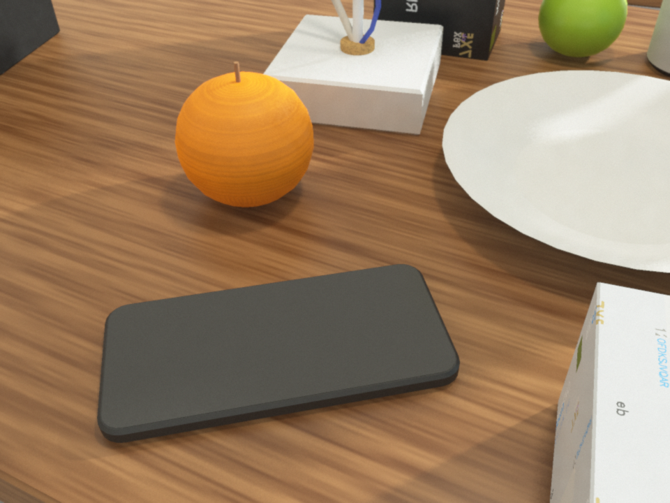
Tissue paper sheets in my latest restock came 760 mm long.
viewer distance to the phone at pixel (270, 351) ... 278 mm
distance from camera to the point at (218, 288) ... 319 mm
